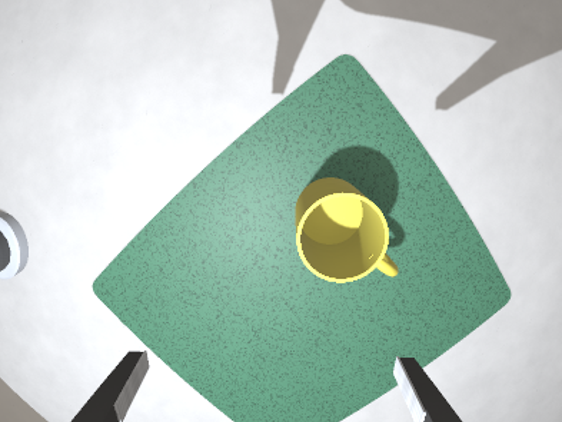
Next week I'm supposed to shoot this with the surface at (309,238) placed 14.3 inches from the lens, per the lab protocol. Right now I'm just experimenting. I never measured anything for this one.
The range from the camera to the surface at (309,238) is 15.1 inches.
